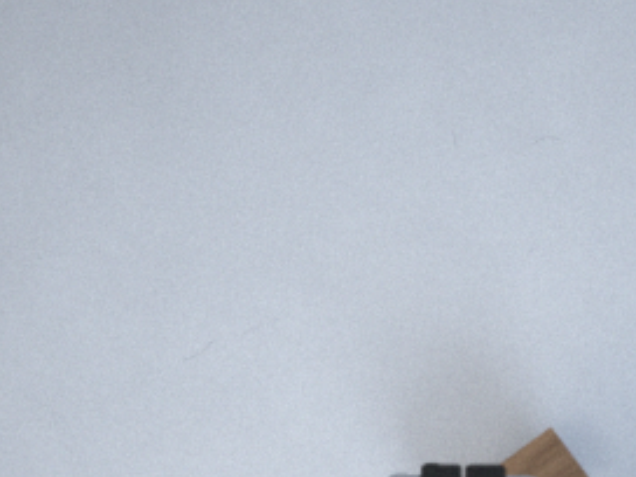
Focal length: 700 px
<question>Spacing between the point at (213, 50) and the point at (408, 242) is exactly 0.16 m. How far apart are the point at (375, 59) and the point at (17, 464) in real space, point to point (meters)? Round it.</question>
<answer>0.28 m</answer>
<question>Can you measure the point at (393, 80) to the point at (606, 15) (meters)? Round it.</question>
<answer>0.13 m</answer>
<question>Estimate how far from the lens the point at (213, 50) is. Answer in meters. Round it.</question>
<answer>0.43 m</answer>
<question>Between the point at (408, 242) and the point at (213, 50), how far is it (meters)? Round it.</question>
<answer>0.16 m</answer>
